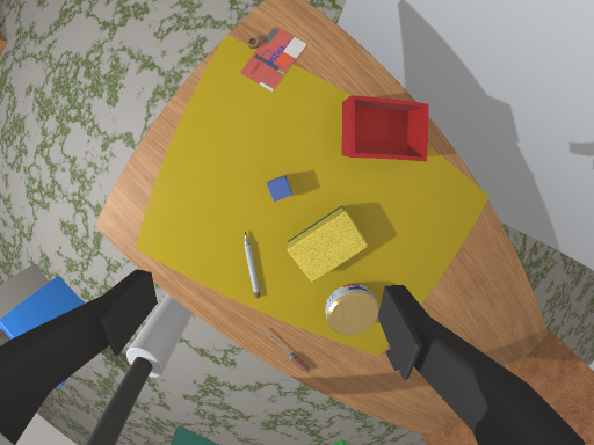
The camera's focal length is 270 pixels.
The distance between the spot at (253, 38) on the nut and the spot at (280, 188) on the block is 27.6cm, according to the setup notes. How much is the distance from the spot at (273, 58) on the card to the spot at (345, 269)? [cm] 42.4cm
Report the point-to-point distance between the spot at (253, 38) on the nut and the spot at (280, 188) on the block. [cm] You said it's 27.6cm.
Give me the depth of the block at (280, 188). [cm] 44.6cm from the camera.
